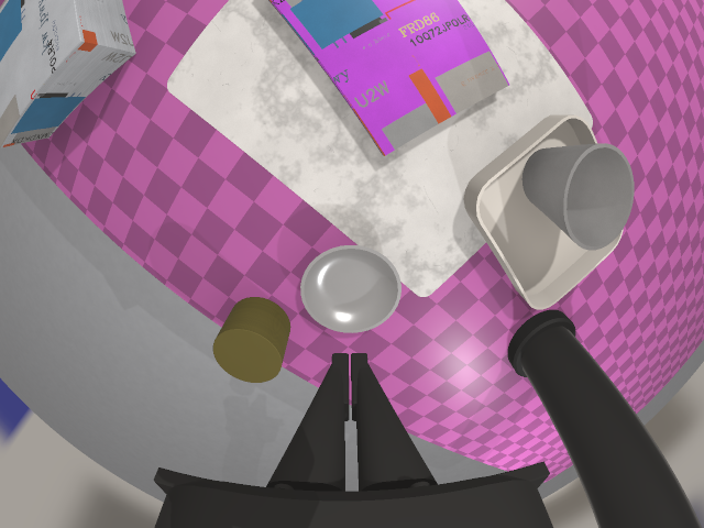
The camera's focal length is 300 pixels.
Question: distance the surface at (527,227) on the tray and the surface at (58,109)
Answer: approx 0.466 m

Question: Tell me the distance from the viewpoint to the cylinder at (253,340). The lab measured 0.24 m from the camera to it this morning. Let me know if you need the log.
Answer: 0.24 m from the camera.

